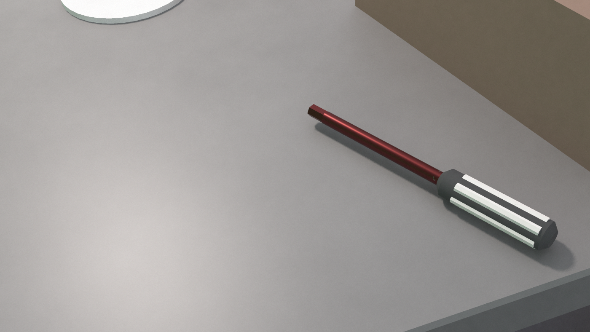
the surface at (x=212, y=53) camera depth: 43.3 centimeters
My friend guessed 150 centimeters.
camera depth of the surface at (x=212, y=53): 43.3 centimeters
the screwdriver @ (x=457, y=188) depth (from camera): 32.5 centimeters
